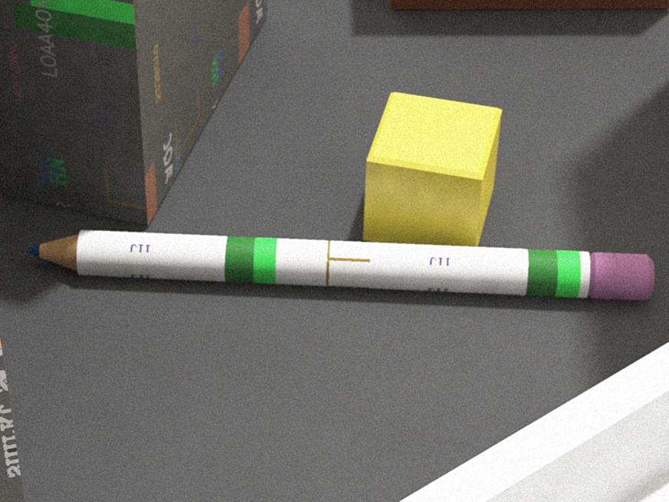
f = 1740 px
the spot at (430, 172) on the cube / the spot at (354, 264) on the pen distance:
21 mm
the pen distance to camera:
309 mm
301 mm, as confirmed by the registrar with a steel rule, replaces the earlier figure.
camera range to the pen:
301 mm
